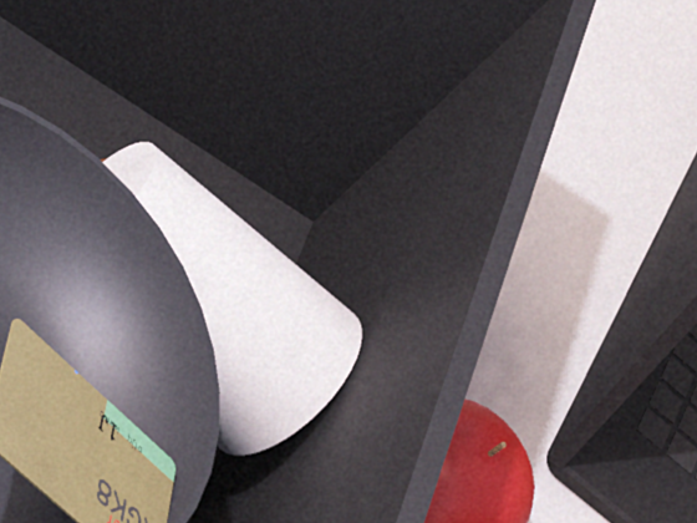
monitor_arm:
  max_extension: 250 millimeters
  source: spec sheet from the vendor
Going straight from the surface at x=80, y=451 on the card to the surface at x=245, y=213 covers 330 millimeters.
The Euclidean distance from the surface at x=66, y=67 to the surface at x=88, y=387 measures 315 millimeters.
